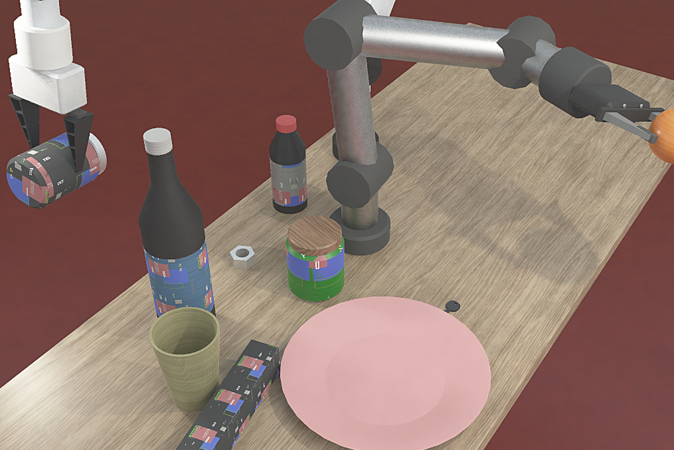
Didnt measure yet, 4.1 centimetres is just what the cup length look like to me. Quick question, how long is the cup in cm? 12.4
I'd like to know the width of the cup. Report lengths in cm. 7
